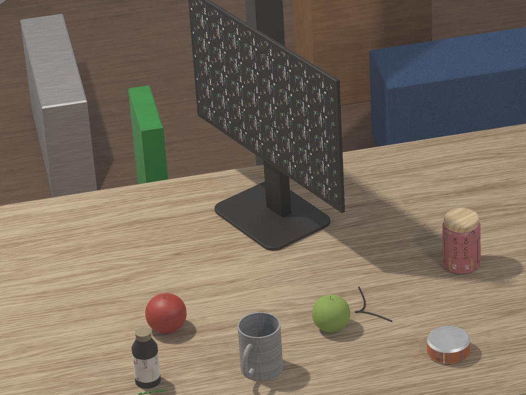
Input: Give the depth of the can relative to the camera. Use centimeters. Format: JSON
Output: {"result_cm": 446}
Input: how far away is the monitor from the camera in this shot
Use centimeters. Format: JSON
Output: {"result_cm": 477}
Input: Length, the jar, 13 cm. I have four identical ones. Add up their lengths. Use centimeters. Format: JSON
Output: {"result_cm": 52}
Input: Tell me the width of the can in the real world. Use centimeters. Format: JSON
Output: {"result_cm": 8}
